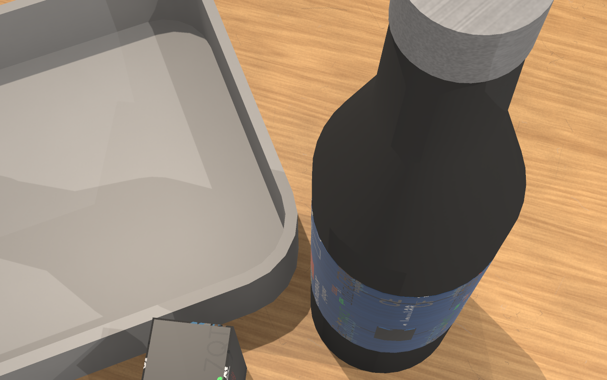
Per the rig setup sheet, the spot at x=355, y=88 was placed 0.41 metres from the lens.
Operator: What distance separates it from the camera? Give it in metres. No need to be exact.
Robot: It's 0.41 metres, as stated.
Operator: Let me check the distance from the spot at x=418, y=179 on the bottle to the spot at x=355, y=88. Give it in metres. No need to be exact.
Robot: 0.21 metres
